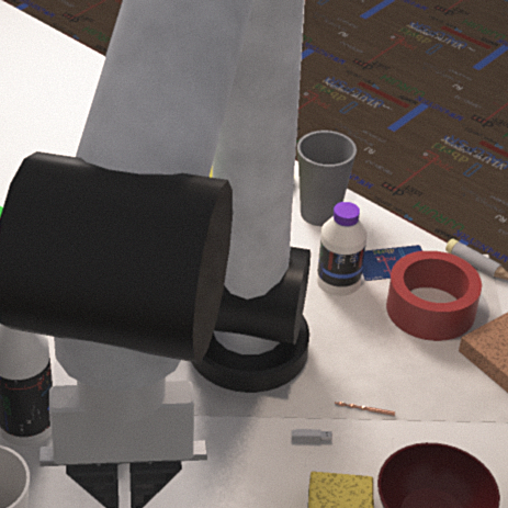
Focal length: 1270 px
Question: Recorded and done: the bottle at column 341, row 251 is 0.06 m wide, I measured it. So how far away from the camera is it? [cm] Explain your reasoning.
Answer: Physical span = 6.0 cm (given)
Edges: (319, 245), (365, 251)
Span in pixels = √((365 − 319)² + (251 − 245)²) = 46 px
Distance from the camera = focal length × physical span ÷ span in pixels = 1270 × 6.0 ÷ 46 = 165.7 cm
